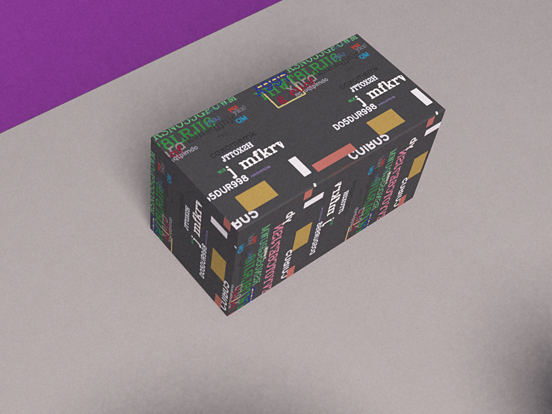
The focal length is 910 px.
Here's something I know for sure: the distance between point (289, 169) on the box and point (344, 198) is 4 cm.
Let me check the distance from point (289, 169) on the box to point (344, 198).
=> Based on your figure, 4 cm.
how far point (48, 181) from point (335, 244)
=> It comes to 15.3 cm.
